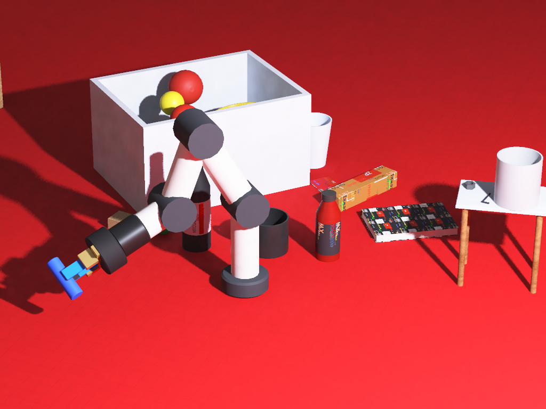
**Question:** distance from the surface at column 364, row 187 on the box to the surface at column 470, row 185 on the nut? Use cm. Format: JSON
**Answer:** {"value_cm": 40}

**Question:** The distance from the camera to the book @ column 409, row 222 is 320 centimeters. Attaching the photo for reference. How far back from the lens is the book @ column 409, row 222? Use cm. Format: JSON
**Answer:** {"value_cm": 320}

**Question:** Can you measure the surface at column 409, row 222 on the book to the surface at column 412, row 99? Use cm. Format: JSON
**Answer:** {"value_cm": 65}

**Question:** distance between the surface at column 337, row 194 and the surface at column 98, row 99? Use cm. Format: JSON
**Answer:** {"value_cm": 52}

